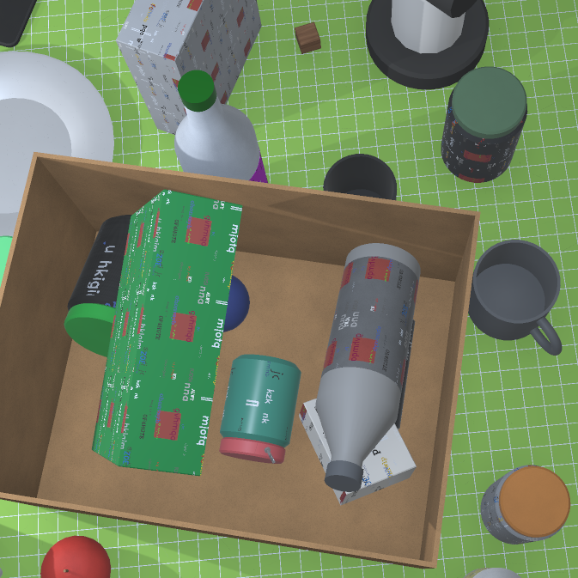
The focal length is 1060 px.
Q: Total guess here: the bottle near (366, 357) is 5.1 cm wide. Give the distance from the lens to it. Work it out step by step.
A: True span ≈ 6.7 cm
Edge pixels: (325, 359), (402, 375)
Span in the image = √((402 - 325)² + (375 - 359)²) = 79 px
Depth = focal length · true span / span in the image = 1060 · 6.7 / 79 = 89.9 cm
